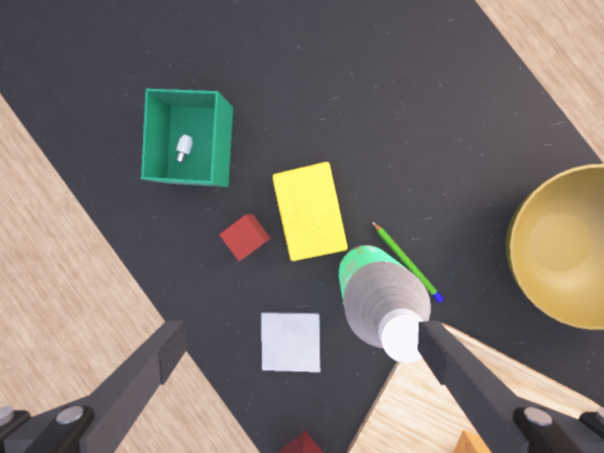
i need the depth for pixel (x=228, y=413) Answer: 133.9 cm
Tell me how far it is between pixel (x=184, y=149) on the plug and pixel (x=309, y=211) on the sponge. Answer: 18.1 cm
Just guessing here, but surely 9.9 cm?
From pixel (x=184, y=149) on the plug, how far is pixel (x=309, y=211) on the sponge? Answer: 18.1 cm
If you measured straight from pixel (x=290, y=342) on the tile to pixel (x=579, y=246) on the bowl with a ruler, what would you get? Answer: 37.2 cm
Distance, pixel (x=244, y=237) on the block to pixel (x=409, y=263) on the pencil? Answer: 20.7 cm
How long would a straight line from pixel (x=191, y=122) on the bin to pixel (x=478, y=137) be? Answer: 36.6 cm
